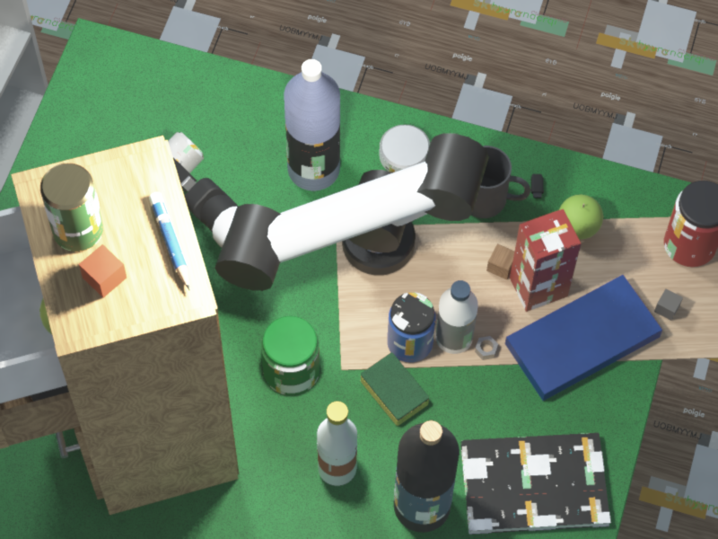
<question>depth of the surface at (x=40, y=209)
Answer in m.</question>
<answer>2.46 m.</answer>
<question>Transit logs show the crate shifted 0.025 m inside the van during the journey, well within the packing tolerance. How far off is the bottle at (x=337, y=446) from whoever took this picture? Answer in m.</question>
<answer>2.79 m.</answer>
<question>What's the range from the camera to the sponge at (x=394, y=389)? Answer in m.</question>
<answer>2.97 m.</answer>
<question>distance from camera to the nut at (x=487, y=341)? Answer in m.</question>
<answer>3.03 m.</answer>
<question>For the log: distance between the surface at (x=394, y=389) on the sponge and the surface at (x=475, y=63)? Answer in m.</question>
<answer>1.35 m.</answer>
